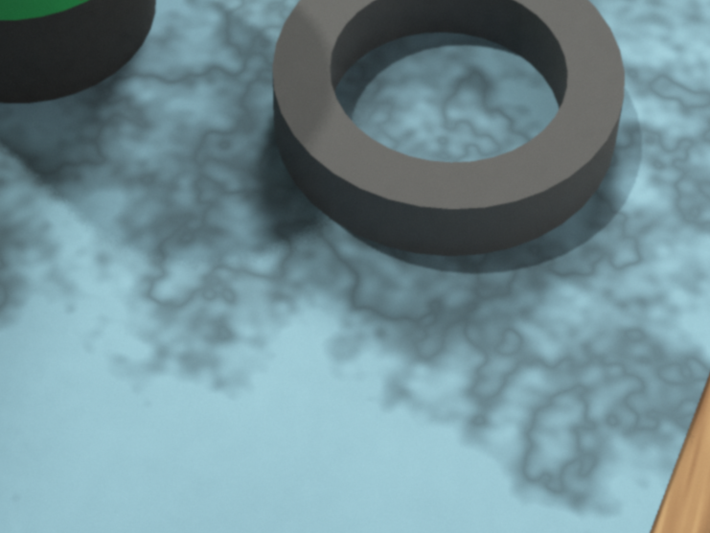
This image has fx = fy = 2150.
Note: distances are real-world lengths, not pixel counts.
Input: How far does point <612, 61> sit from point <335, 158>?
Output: Roughly 9.8 cm
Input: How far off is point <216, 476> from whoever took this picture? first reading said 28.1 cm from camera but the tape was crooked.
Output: Roughly 62.3 cm
